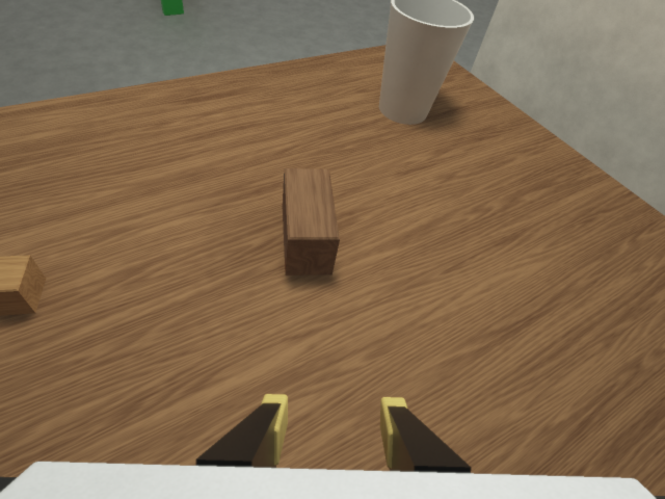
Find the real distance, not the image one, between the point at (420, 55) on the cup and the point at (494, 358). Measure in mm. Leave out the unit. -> 292
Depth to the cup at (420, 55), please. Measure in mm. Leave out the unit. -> 413
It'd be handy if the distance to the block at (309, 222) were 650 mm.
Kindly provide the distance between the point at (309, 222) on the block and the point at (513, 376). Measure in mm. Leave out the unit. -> 182
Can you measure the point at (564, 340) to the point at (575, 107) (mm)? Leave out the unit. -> 457
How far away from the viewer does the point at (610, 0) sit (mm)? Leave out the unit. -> 547
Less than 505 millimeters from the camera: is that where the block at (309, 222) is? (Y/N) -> Y
